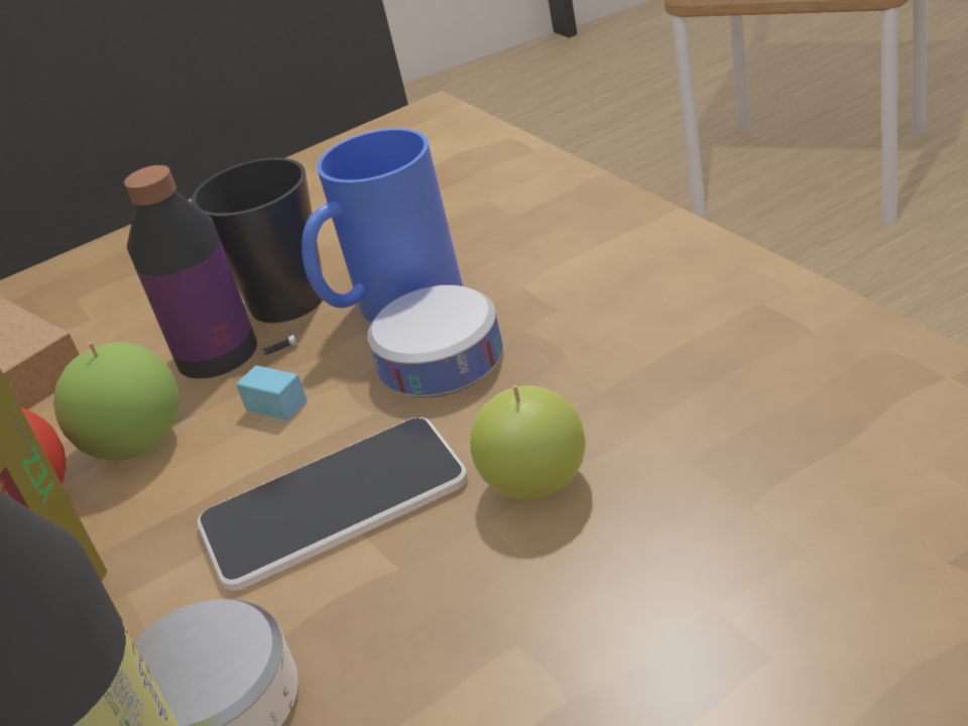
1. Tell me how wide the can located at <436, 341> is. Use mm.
82 millimeters
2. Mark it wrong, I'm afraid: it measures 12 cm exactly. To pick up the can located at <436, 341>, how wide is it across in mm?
120 millimeters
